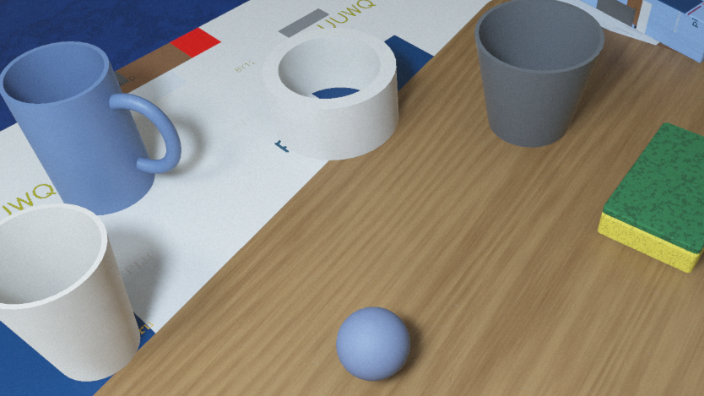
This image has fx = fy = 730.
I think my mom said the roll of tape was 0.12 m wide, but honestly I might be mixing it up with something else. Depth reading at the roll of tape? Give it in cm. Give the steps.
Physical size ≈ 9.3 cm
Edges: (268, 99), (396, 88)
Size in the image = √((396 − 268)² + (99 − 88)²) = 128 px
Depth = focal length × physical size / size in the image = 730 × 9.3 / 128 = 53.0 cm
